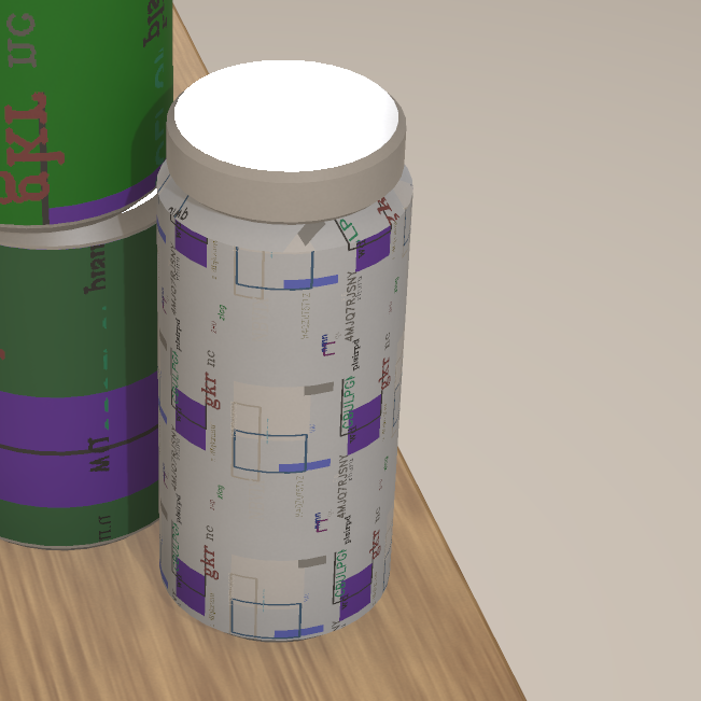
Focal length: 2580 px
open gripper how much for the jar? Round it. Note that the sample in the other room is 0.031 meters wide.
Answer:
0.06 meters
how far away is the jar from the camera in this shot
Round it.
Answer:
0.64 meters
